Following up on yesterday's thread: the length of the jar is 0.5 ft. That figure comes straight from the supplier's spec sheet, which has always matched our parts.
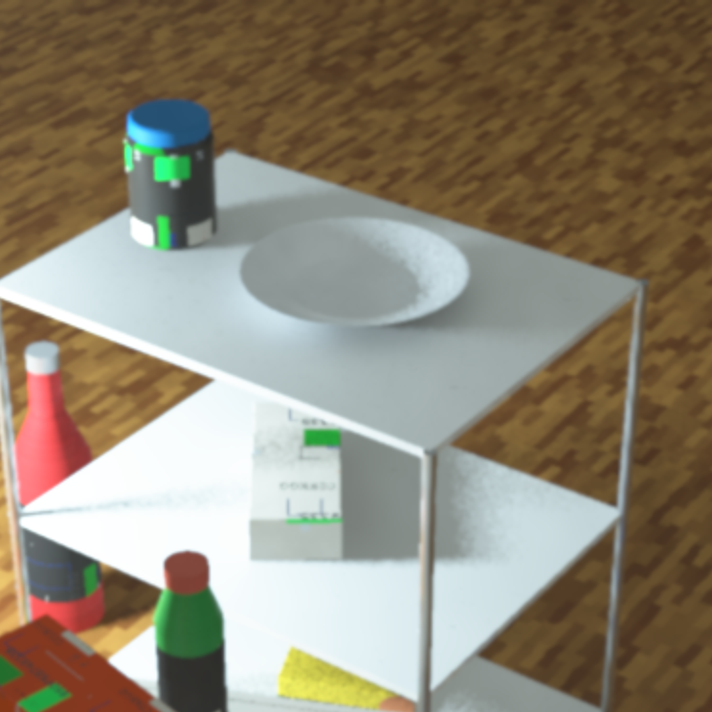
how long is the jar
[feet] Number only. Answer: 0.5
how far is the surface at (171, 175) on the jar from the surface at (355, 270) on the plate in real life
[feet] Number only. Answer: 0.7
